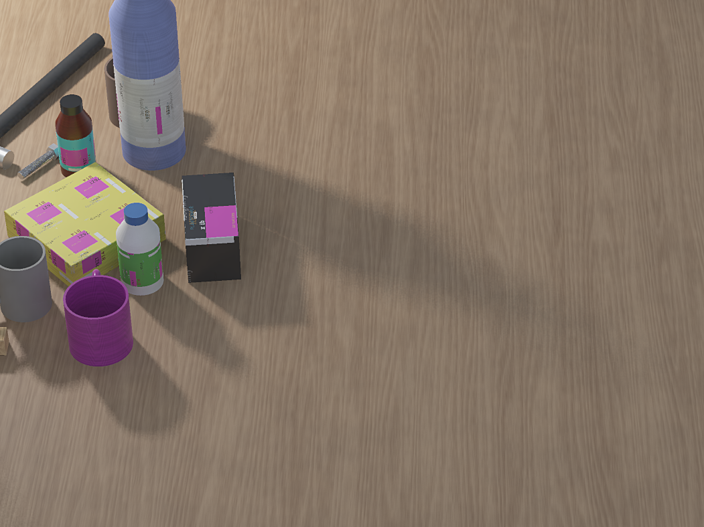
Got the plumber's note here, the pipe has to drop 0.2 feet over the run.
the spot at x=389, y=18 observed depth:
10.5 feet
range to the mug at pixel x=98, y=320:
8.5 feet
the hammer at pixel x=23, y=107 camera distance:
9.8 feet
